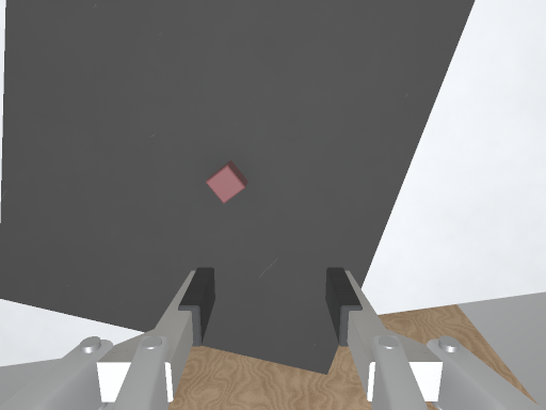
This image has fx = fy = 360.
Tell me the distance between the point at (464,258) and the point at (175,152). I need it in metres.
0.351
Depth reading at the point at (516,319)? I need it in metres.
1.184
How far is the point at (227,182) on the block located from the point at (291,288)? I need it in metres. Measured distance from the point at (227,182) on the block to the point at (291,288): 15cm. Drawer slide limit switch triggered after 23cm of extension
0.15
